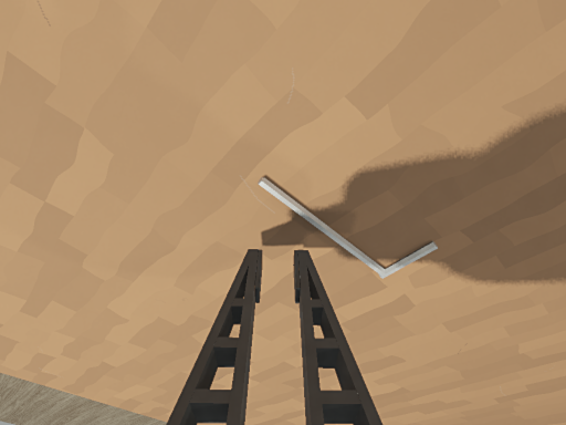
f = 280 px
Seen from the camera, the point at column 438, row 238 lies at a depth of 0.126 m.
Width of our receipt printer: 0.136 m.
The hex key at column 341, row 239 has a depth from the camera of 0.125 m.
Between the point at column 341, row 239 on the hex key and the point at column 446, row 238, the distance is 0.048 m.
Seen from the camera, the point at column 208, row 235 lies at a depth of 0.13 m.
